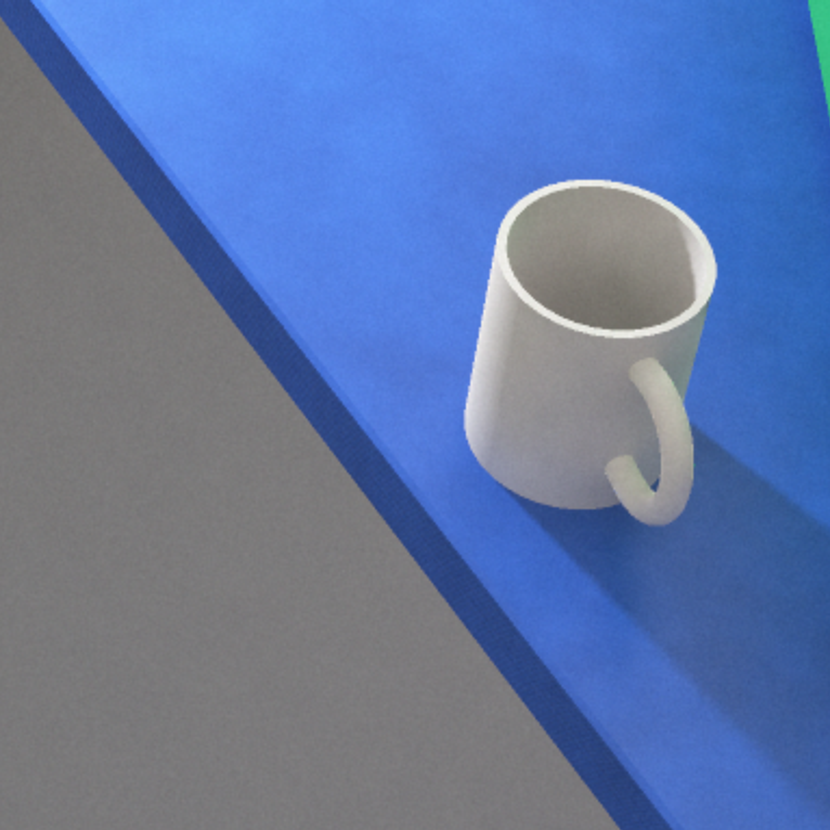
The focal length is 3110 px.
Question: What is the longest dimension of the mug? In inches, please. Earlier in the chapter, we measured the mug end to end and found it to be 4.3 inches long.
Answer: 4.3 inches

